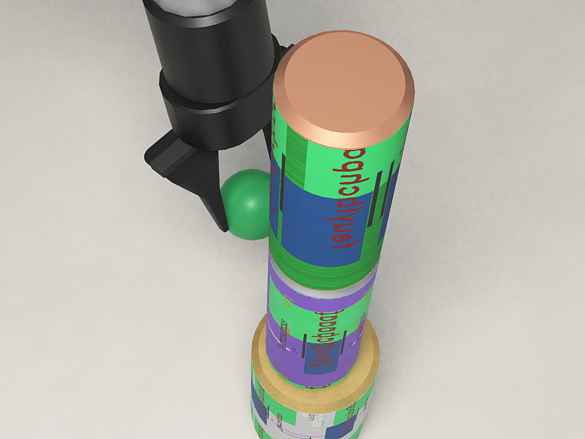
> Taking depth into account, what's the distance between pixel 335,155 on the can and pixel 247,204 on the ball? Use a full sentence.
Between pixel 335,155 on the can and pixel 247,204 on the ball, the distance is 25.6cm.
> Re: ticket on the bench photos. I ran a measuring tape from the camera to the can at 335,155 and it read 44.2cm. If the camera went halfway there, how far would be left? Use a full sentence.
Going by the figure you gave, it's 22.1cm.
